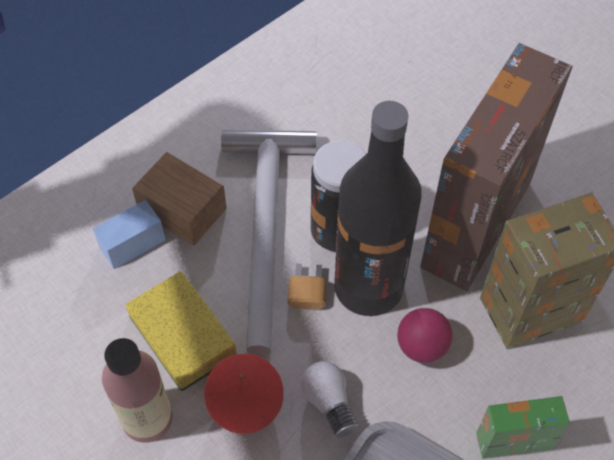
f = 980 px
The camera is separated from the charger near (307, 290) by 40.6 inches.
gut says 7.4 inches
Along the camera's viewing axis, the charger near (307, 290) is 40.6 inches out.
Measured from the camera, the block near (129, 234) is 41.1 inches away.
